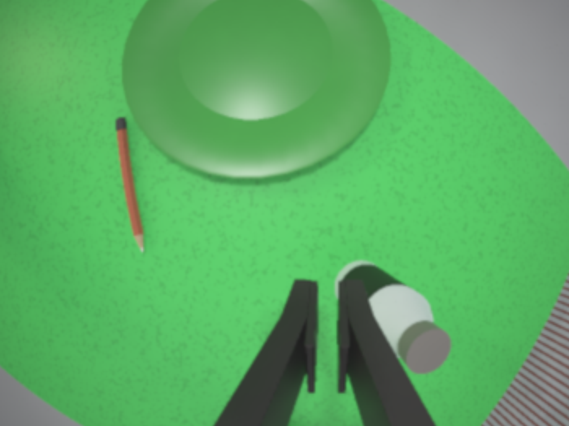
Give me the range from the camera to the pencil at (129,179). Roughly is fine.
25 centimetres.
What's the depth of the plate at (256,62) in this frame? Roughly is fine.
25 centimetres.
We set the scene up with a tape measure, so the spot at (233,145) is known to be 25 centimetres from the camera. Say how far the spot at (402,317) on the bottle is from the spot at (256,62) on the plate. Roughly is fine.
24 centimetres.
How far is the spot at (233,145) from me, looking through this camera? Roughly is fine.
25 centimetres.
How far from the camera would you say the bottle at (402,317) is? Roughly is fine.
16 centimetres.
